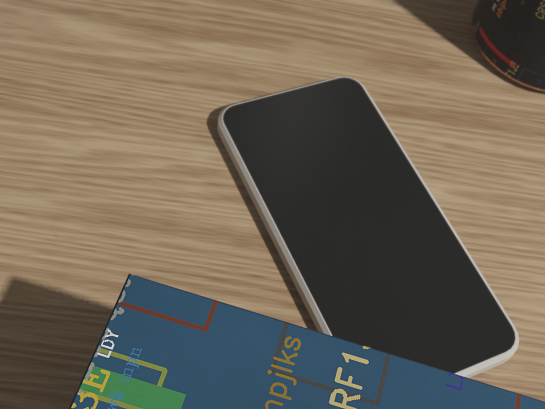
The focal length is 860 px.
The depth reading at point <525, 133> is 39.7 centimeters.
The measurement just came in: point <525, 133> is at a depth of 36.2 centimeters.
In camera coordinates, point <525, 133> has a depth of 36.2 centimeters.
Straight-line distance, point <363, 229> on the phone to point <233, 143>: 6.1 centimeters.
